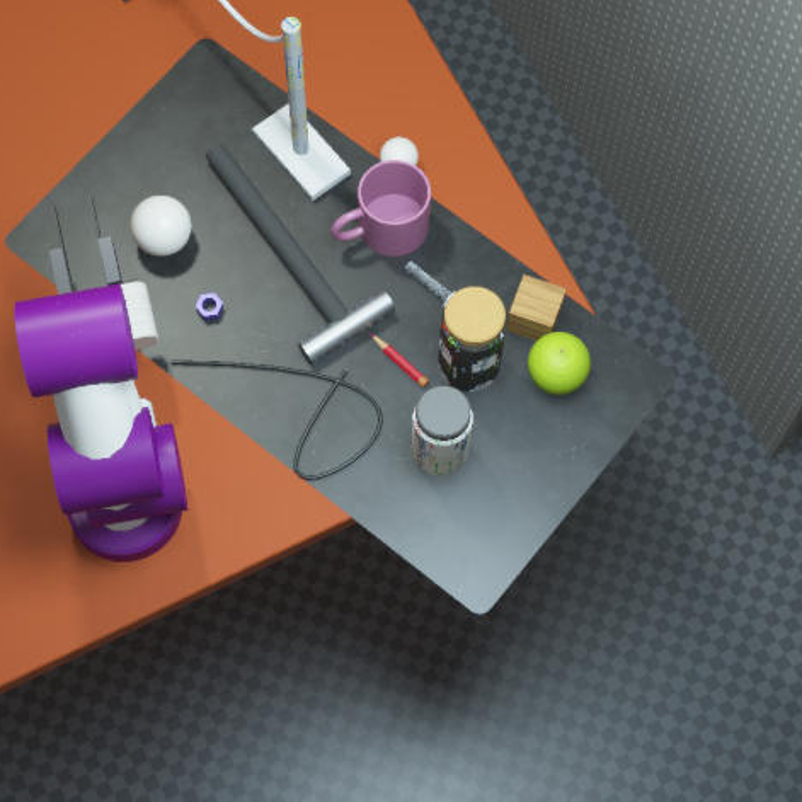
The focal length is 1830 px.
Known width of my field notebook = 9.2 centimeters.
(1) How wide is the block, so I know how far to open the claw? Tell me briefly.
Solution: Measured across, the block comes to 5 centimeters.
